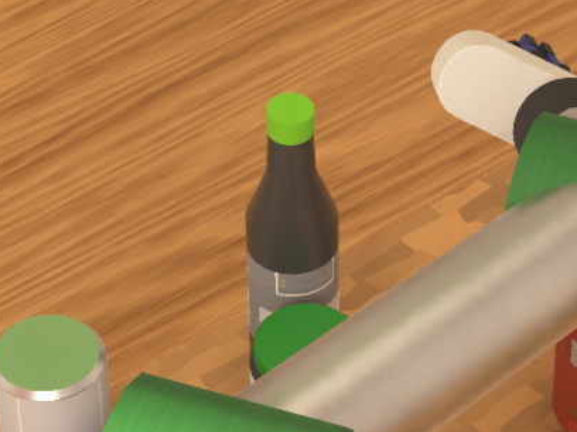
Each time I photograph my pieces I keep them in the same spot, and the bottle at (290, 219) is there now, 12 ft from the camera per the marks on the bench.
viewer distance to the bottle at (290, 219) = 12 ft.
